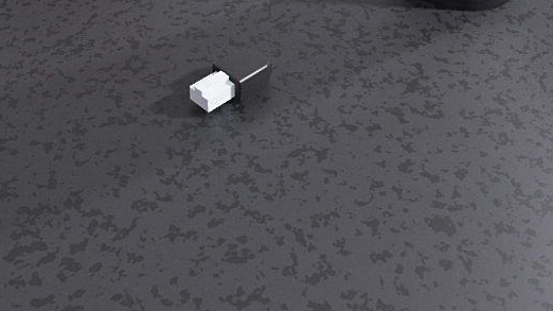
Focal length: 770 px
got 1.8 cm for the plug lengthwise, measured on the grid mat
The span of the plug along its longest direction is 1.8 cm.
